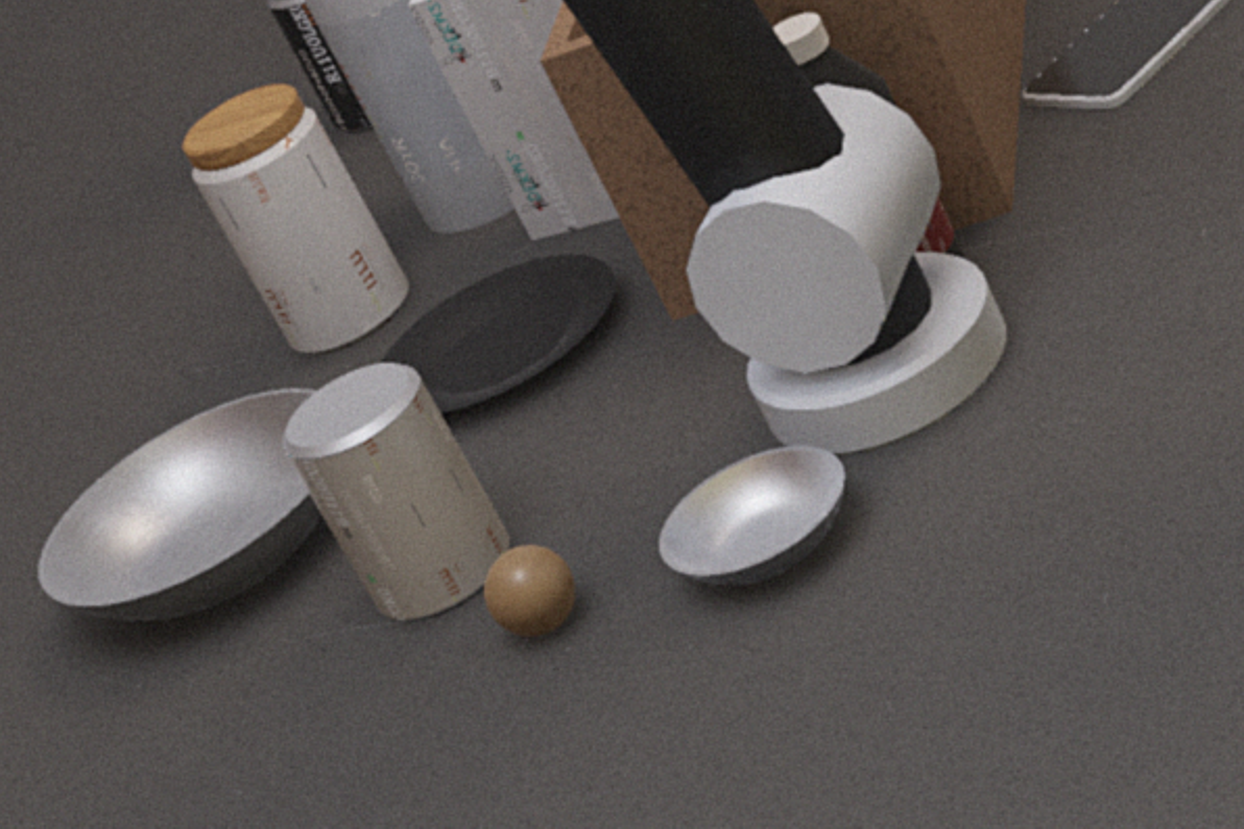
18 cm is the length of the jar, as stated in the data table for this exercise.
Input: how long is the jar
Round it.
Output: 18 cm.
